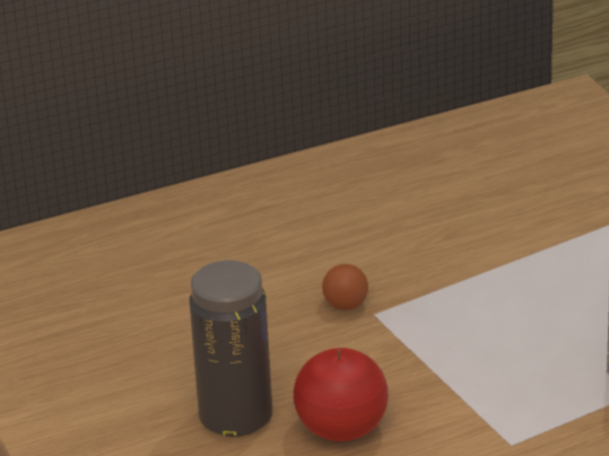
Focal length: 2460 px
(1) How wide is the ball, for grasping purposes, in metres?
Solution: 0.04 meters
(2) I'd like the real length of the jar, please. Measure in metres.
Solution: 0.16 meters
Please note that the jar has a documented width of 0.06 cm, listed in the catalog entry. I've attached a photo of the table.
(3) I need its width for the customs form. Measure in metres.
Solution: 0.06 cm can't be right. It looks like about 0.06 meters.
